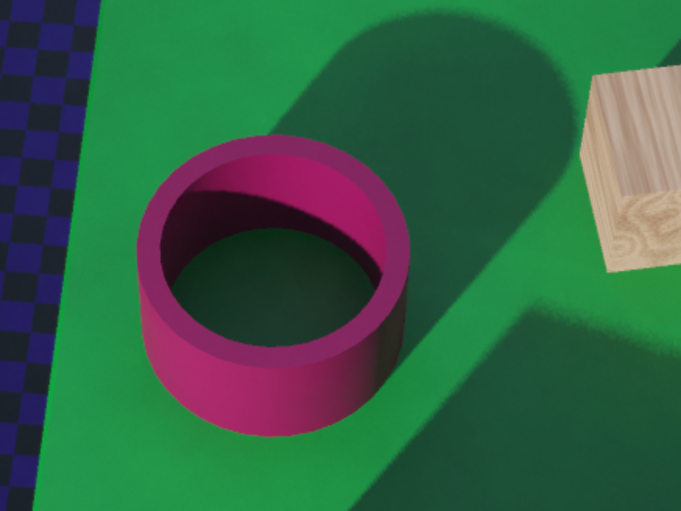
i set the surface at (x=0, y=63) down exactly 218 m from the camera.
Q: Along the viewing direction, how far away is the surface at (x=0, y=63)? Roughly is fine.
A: Roughly 218 cm. The 218 m figure must have the wrong number or unit.
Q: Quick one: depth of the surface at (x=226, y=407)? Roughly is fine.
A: 99 cm
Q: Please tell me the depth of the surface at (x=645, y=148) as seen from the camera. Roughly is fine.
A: 100 cm
